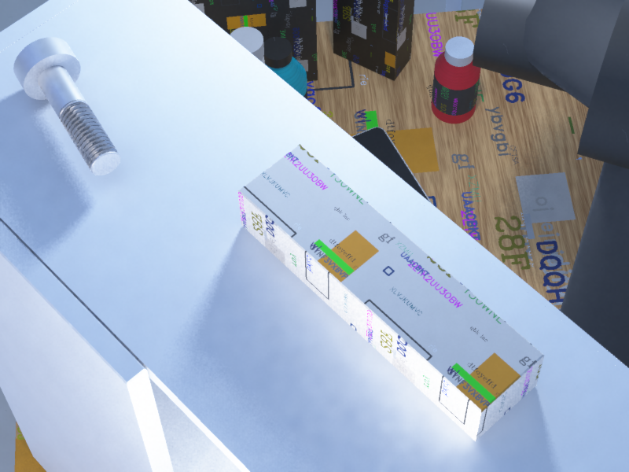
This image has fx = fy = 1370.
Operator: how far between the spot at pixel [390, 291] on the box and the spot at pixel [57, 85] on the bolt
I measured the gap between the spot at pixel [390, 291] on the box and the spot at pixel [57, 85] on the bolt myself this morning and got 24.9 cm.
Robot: 24.9 cm
